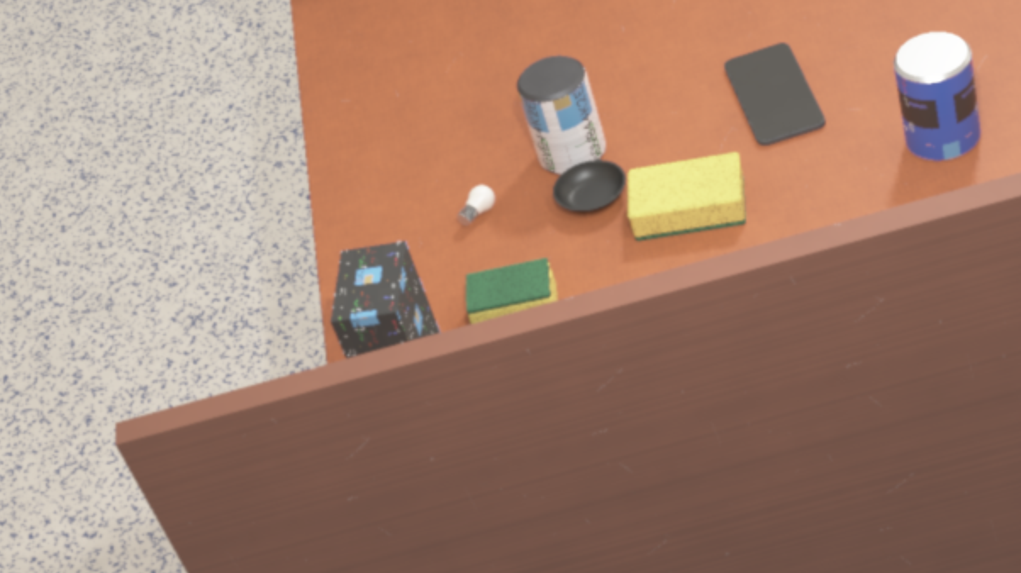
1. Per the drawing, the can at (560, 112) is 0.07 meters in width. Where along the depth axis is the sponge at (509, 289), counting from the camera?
2.1 meters.
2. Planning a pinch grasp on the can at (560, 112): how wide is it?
0.07 meters wide.
